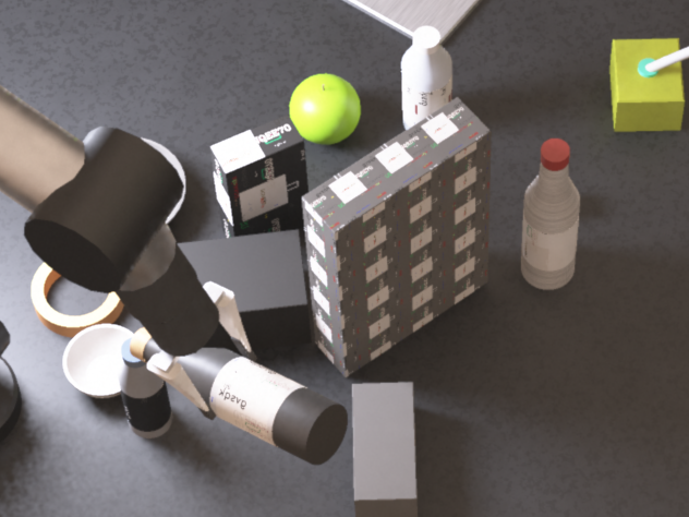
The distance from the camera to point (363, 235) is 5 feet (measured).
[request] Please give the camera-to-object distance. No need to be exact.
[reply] 5 feet.
